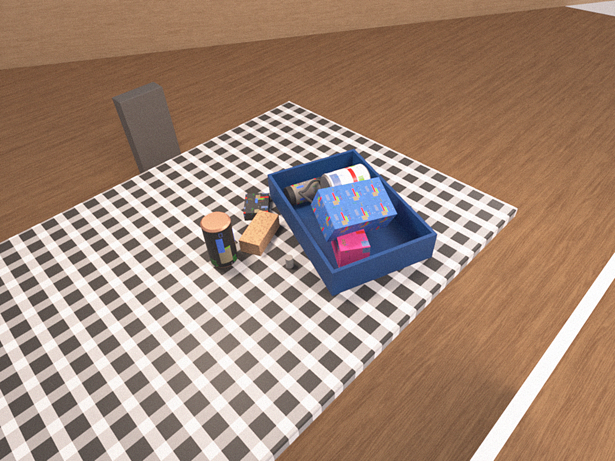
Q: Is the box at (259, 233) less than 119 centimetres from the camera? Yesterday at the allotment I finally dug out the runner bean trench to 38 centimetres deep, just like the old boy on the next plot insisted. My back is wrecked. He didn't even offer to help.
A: Yes.
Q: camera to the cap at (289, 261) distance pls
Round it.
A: Roughly 98 centimetres.
